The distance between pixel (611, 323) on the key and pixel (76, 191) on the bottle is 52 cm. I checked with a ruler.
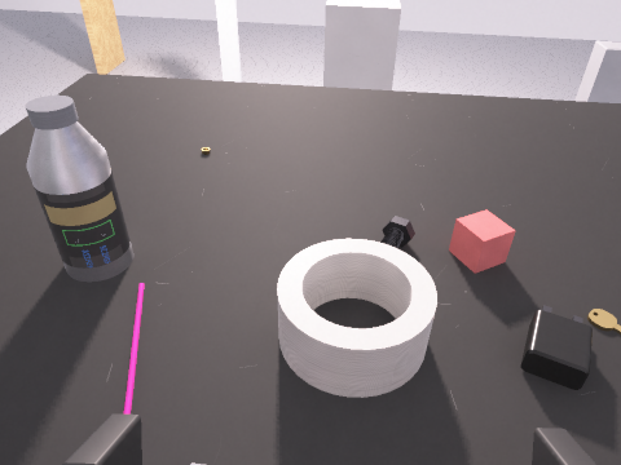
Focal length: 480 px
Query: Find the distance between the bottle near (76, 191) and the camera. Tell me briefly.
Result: That's 45 cm.
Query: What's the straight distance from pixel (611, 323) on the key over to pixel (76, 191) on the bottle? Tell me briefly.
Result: It's 52 cm.
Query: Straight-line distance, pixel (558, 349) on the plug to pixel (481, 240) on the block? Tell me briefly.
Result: 14 cm
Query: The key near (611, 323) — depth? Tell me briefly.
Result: The depth is 46 cm.
